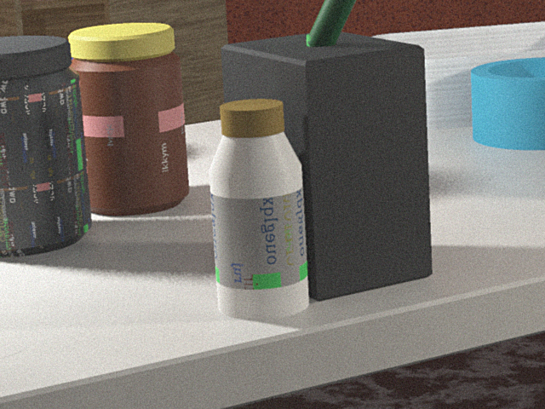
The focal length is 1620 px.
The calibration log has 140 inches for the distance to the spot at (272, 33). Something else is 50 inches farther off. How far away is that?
190 inches.

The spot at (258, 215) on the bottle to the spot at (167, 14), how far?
77 inches.

